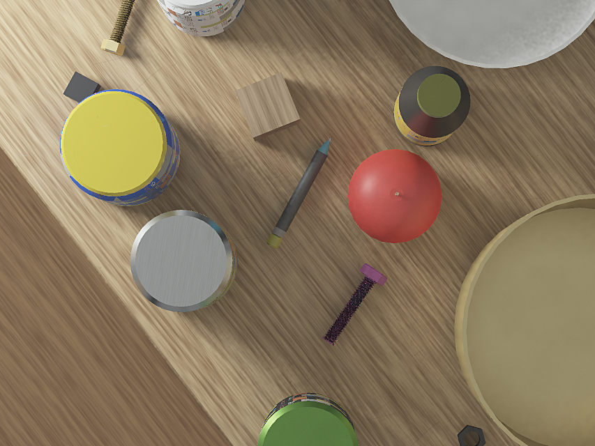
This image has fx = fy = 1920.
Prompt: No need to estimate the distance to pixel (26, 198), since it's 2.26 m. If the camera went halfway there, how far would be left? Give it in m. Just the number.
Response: 1.13

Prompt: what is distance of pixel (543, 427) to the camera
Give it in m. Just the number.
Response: 1.48

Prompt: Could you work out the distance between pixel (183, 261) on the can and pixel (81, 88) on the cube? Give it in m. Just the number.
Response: 0.18

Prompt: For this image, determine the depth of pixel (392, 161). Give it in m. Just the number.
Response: 1.44

